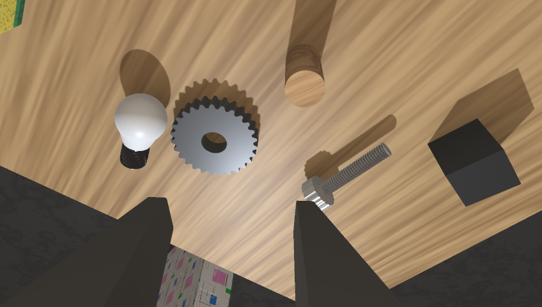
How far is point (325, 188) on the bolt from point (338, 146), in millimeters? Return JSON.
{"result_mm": 30}
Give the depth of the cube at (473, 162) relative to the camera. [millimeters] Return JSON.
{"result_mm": 185}
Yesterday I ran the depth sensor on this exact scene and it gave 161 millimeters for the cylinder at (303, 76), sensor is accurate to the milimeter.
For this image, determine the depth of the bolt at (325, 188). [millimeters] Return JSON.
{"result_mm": 235}
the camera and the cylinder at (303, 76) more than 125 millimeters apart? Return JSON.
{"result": true}
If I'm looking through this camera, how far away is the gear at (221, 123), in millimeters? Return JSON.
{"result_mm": 210}
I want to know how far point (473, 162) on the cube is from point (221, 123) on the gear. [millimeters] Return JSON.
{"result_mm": 153}
